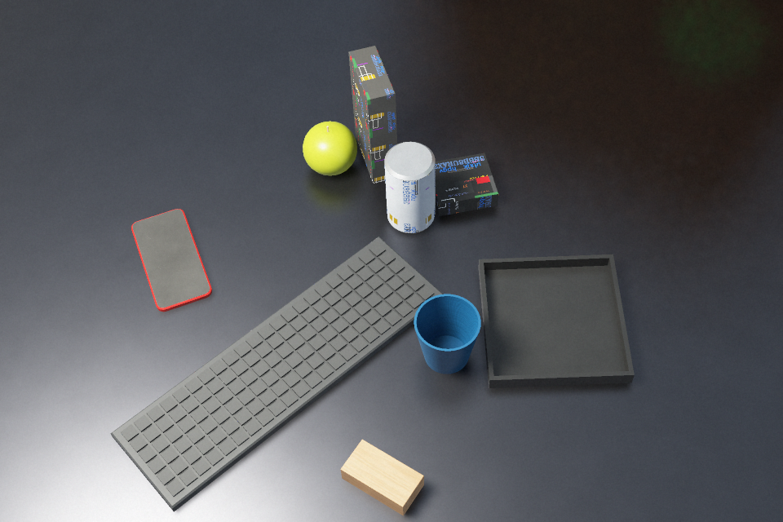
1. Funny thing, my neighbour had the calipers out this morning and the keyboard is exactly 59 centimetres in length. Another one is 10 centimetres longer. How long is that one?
69 centimetres
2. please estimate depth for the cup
Around 188 centimetres
